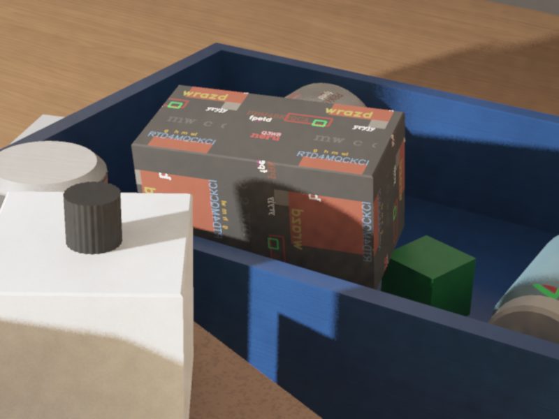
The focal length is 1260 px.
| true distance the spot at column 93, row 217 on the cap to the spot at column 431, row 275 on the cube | 274 mm. |
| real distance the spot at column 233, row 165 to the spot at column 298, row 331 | 94 mm. |
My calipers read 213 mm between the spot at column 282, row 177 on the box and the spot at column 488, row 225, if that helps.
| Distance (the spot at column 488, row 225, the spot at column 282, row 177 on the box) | 213 mm. |
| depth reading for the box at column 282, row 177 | 614 mm. |
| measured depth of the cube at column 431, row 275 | 647 mm. |
